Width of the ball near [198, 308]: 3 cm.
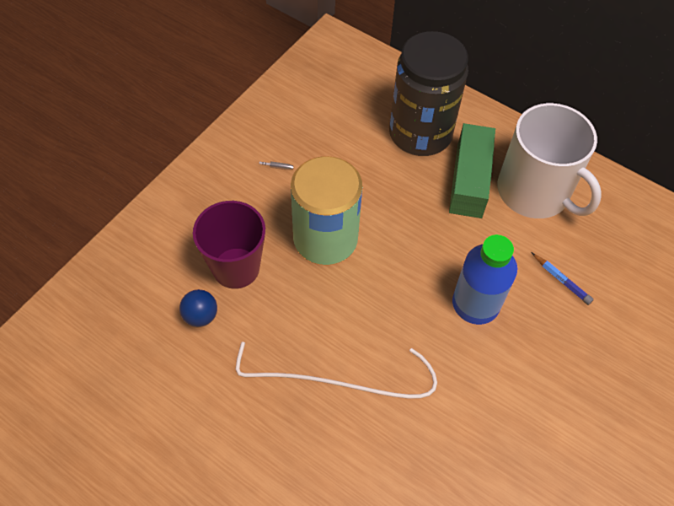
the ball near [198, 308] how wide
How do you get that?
Actual size ≈ 3.0 cm (given)
Answer: 3.0 cm
